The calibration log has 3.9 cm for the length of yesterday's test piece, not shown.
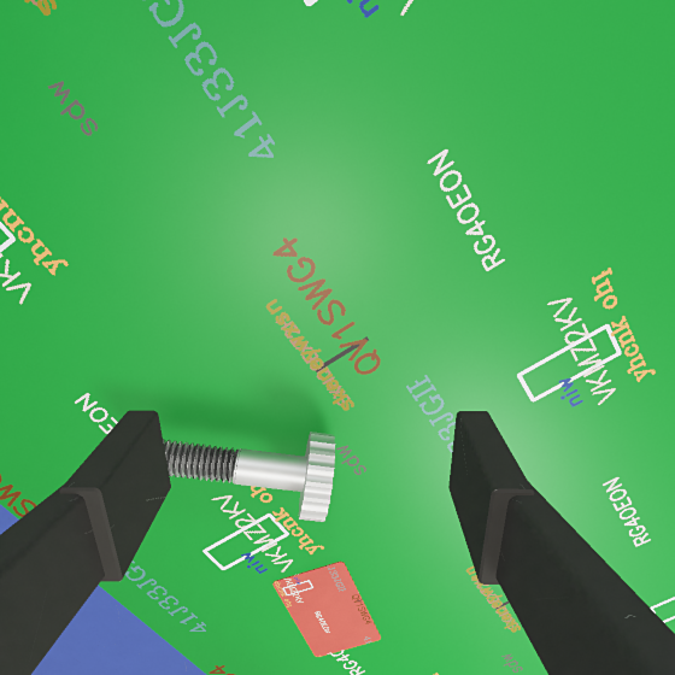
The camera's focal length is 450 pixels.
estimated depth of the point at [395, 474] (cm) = 28.6
